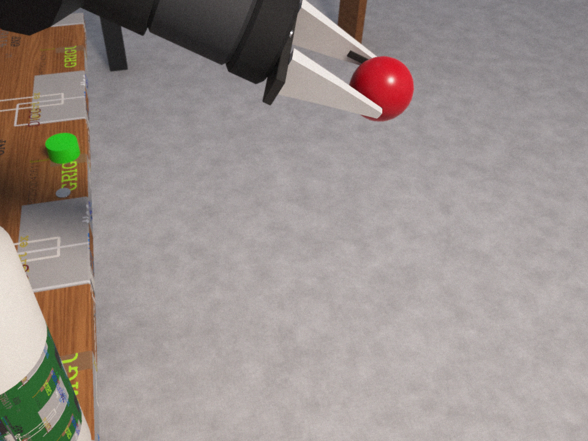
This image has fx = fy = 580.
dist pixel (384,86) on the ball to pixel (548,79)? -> around 230.8 cm
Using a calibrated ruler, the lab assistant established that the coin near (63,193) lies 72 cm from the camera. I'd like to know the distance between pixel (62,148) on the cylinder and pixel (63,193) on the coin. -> around 7.3 cm
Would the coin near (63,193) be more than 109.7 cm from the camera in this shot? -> no
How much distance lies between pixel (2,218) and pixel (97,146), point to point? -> around 136 cm
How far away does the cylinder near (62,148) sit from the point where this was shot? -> around 75.6 cm
